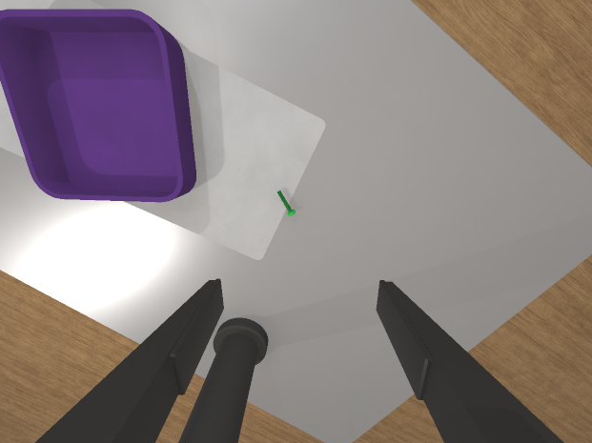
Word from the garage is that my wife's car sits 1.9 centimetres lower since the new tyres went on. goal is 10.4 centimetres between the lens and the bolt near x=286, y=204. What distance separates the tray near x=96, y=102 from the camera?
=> 29.8 centimetres
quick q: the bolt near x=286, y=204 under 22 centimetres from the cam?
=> No
